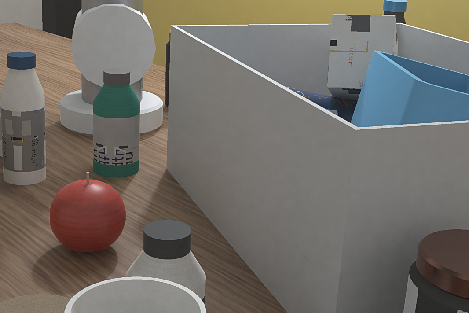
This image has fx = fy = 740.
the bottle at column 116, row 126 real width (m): 0.052
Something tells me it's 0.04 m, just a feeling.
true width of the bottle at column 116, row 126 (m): 0.052
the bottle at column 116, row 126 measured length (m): 0.123
